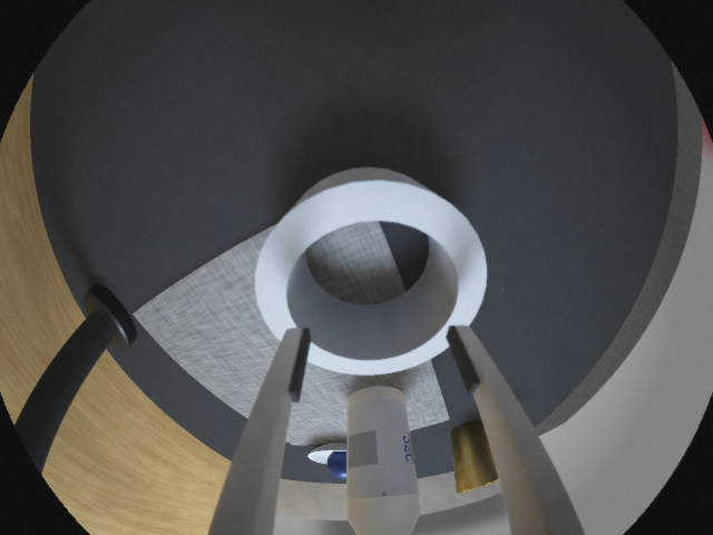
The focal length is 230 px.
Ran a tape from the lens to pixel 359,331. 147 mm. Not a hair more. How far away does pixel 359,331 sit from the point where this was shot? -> The depth is 147 mm.
